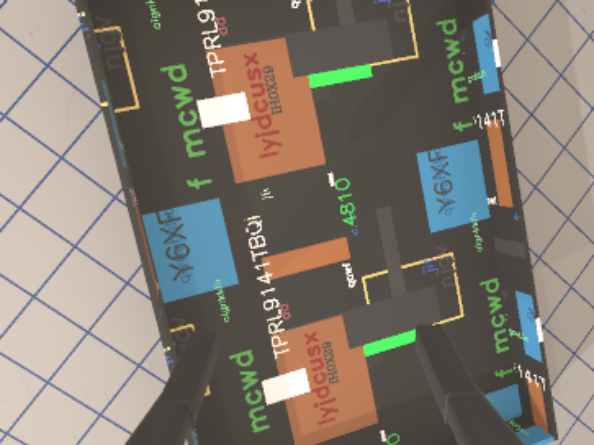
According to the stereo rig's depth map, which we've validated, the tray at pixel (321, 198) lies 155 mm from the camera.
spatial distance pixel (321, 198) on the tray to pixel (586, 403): 123 mm.
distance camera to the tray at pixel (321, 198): 155 mm.
